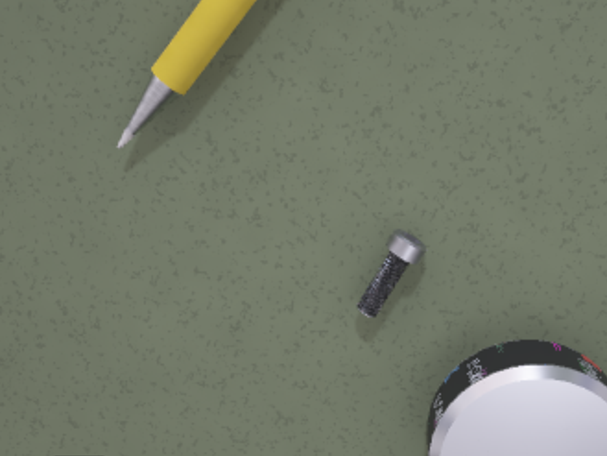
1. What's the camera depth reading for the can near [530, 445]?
~28 cm.
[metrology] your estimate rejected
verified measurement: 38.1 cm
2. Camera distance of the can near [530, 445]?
38.1 cm.
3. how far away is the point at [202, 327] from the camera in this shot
~44.2 cm.
